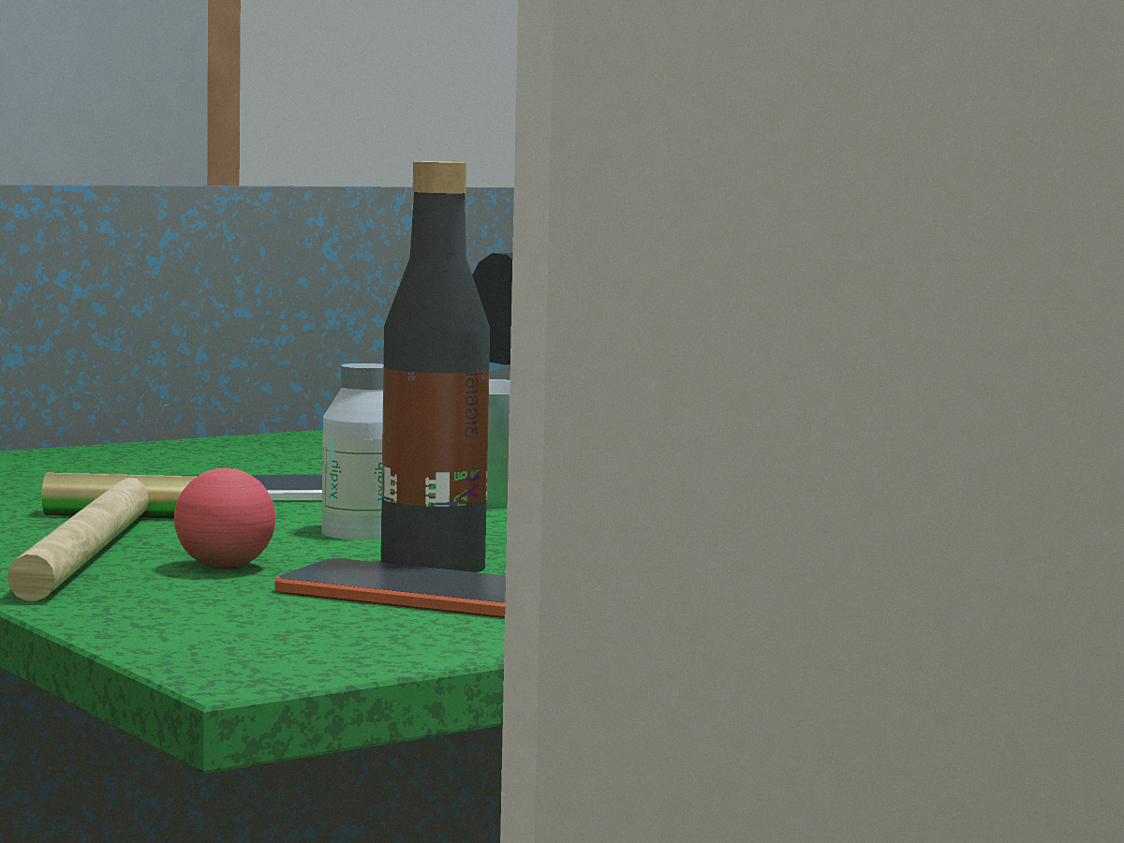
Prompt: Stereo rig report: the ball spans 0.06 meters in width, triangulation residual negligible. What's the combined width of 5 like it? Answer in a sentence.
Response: That comes to 0.3 meters.

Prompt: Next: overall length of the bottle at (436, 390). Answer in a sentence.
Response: The true length of the bottle at (436, 390), not its pixel size, is 0.25 meters.

